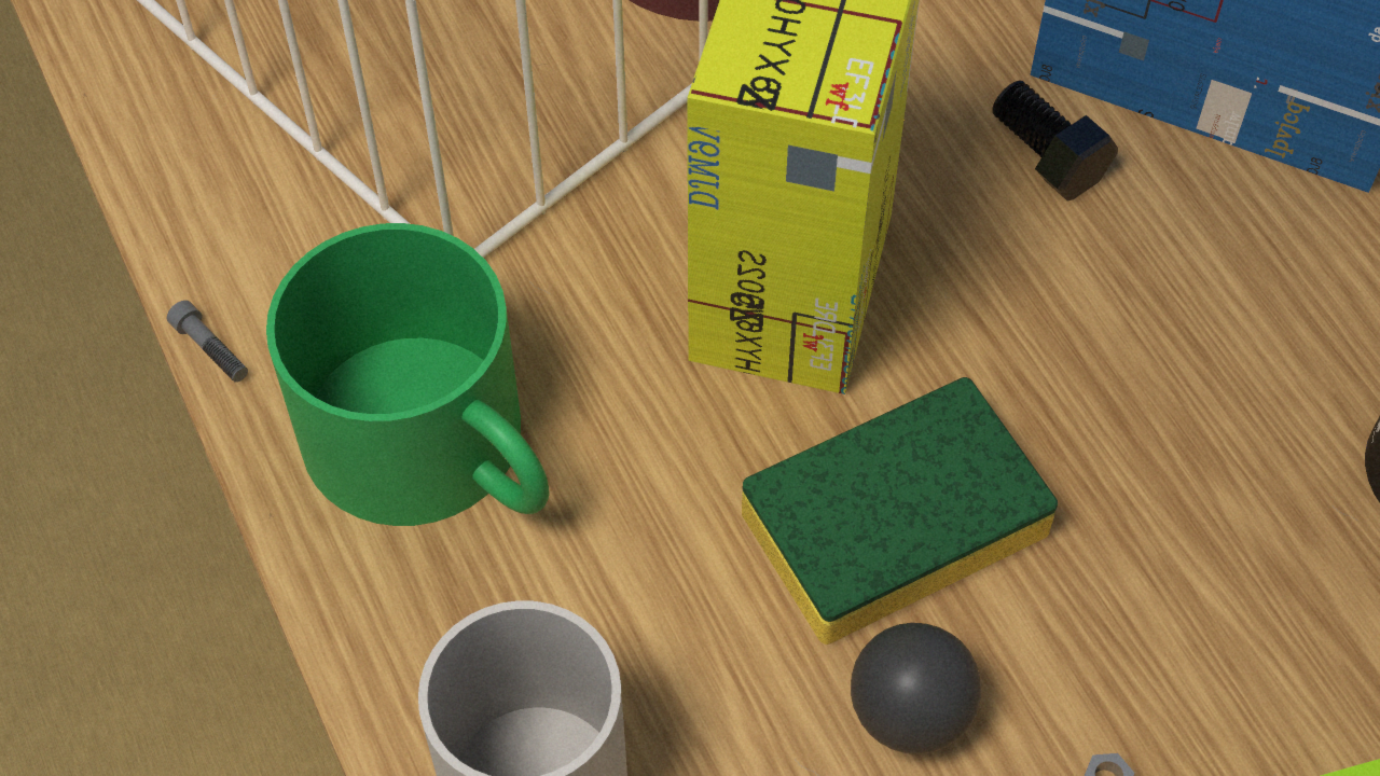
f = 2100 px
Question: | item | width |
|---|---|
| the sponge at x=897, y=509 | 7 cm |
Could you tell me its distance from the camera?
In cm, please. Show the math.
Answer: Actual size = 7.0 cm (as stated)
Endpoints: (859, 426), (939, 589)
Size in the image = sqrt((939 - 859)**2 + (589 - 426)**2) = 182 px
Distance = focal length * actual size / size in the image = 2100 * 7.0 / 182 = 80.8 cm
